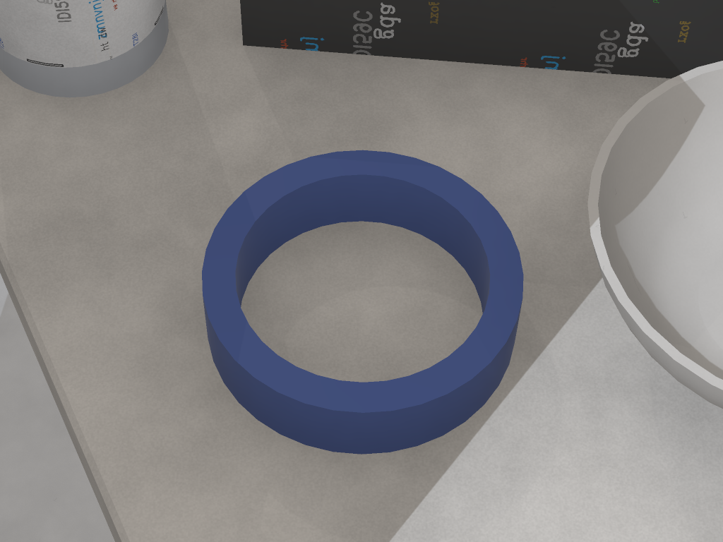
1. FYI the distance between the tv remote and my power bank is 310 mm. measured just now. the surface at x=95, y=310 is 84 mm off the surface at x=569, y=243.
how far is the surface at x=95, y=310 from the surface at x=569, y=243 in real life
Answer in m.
0.084
